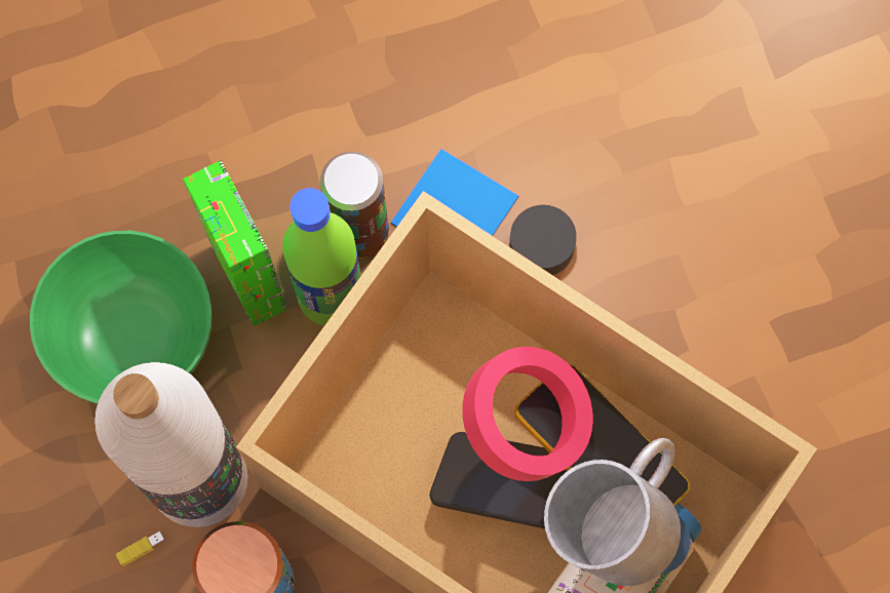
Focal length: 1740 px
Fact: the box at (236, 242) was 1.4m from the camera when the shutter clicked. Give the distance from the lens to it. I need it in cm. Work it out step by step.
Depth ≈ 140.0 cm (given)
So the depth is 140.0 cm.
